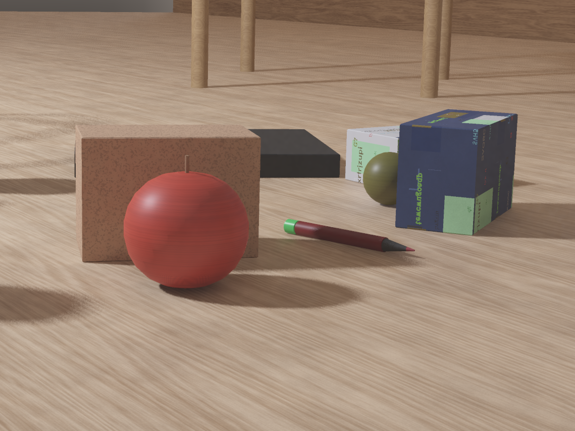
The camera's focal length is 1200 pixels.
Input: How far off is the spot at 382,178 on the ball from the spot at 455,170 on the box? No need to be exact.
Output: Around 10 cm.
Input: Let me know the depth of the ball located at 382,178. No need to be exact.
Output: 97 cm from the camera.
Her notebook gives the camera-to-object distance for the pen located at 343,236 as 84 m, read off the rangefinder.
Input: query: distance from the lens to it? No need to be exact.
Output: About 84 cm, going by the photo. Is 84 m a typo?
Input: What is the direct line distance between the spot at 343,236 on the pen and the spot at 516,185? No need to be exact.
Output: Approximately 32 cm.
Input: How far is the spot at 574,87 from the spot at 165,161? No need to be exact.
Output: Looks like 157 cm.
